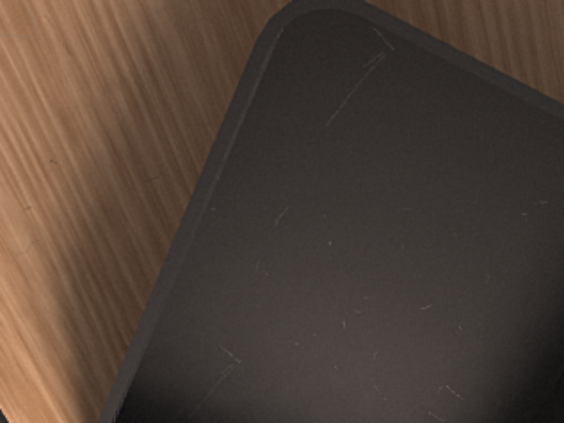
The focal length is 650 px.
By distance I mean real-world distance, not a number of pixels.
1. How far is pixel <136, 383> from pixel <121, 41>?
4.6 inches
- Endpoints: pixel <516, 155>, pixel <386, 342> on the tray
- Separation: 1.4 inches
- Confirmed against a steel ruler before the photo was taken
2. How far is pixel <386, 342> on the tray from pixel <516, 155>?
1.4 inches
